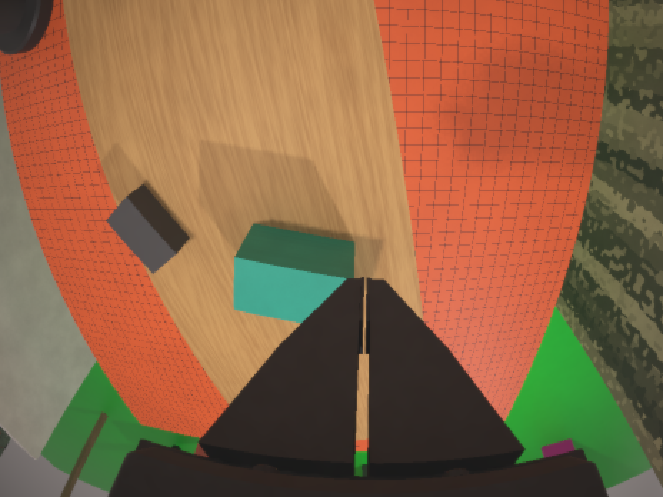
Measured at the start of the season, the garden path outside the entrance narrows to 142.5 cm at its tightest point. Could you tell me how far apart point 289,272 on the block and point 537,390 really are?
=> around 184 cm
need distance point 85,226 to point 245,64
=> around 23.5 cm
